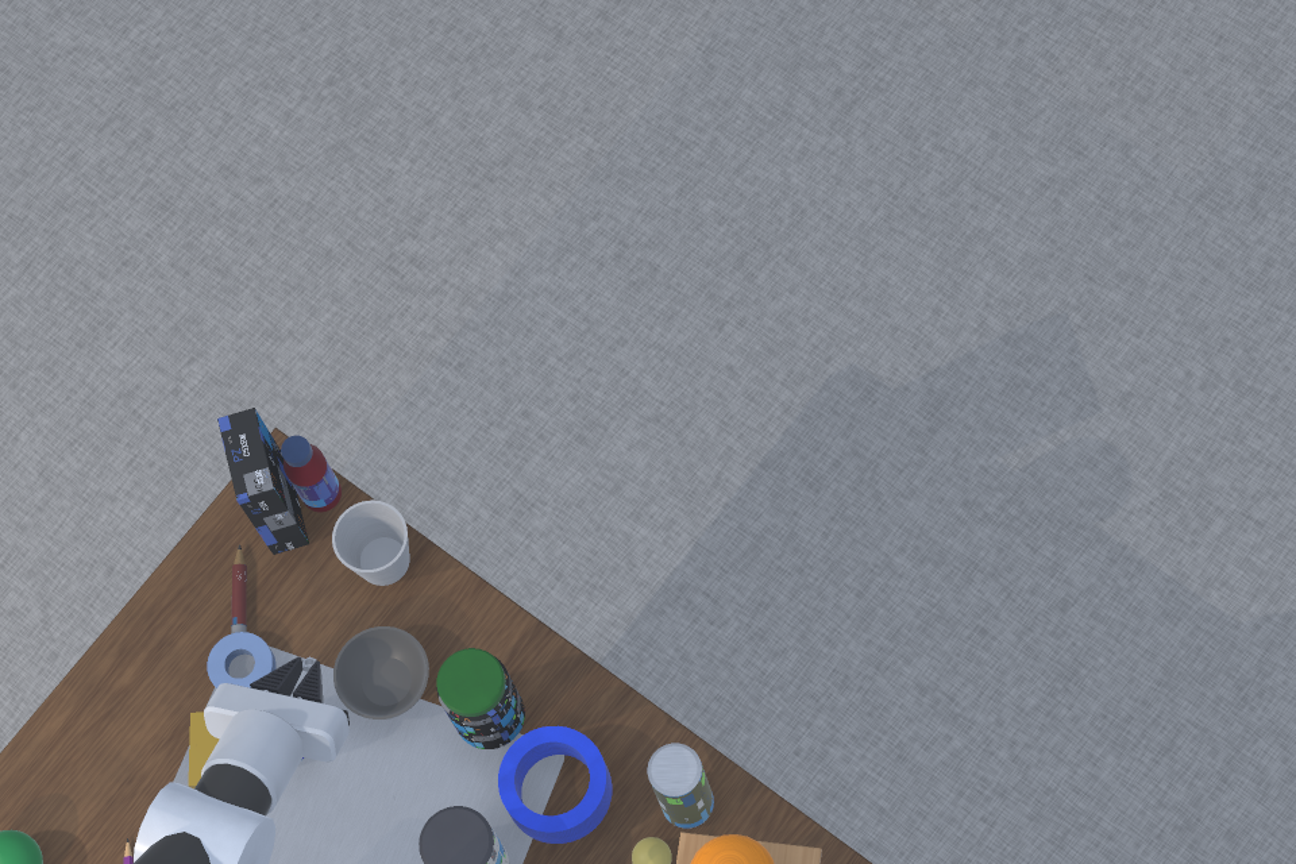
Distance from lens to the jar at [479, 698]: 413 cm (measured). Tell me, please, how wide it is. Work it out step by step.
Depth = 413.0 cm (from the question)
Opposite edges: (447, 715), (512, 682)
Span in the image = √((512 - 447)² + (715 - 682)²) = 73 px
Focal length ≈ 3270 px
True span = depth · span in the image / focal length = 413.0 · 73 / 3270 = 9.2 cm
